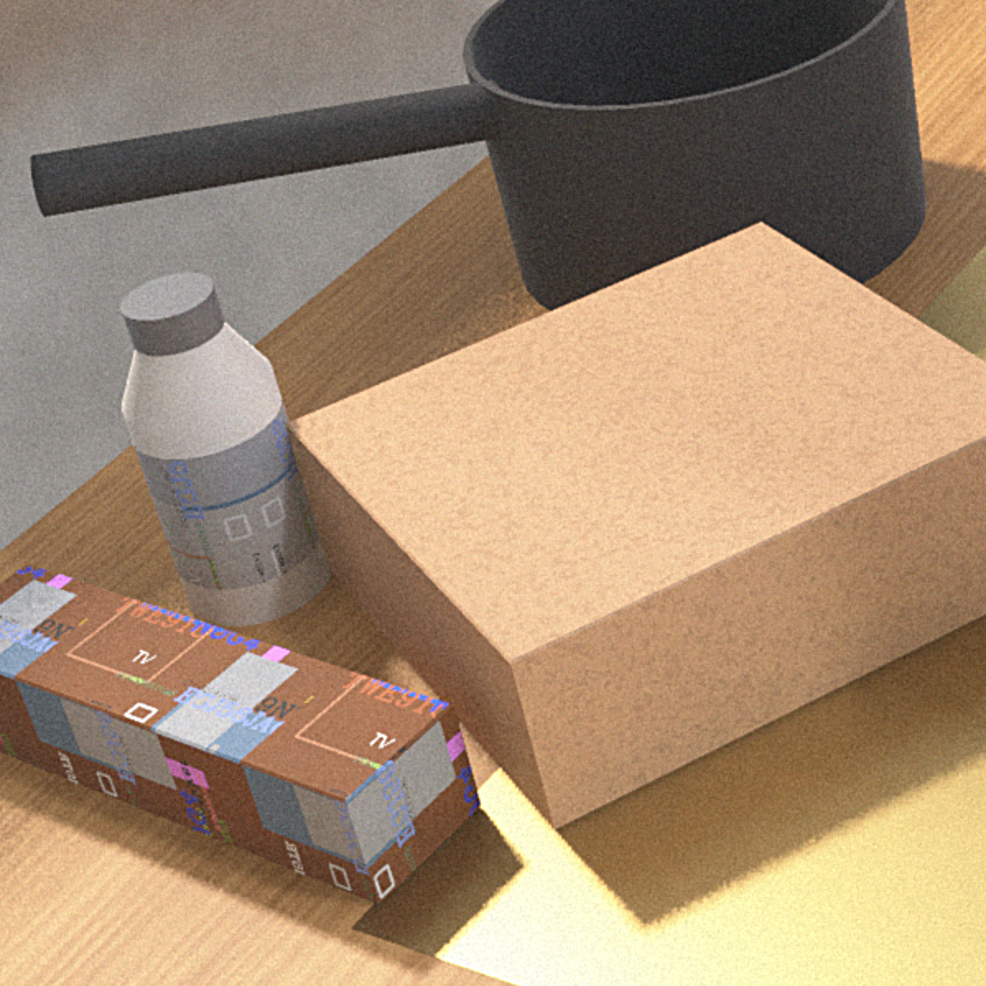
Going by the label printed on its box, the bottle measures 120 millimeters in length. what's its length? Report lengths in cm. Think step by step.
Physical size = 12.0 cm (your figure)
So the length is 12.0 cm.
